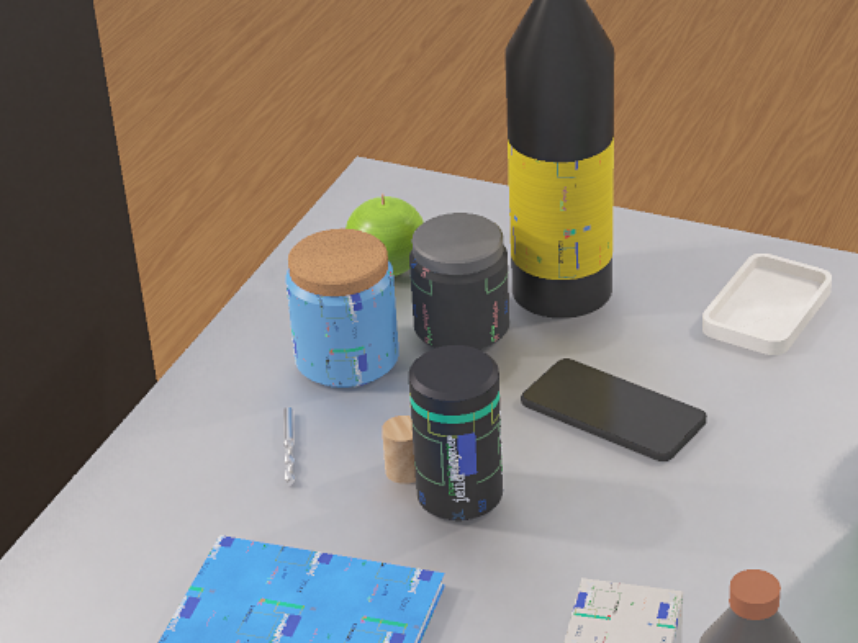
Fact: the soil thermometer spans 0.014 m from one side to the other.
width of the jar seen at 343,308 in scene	0.08 m
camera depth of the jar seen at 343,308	1.57 m
